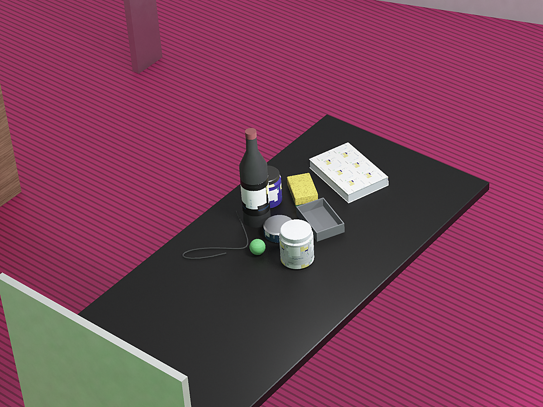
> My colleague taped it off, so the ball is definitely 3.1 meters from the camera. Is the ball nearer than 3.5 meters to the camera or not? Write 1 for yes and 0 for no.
1
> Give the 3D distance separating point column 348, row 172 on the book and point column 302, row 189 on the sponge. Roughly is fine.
0.1 meters
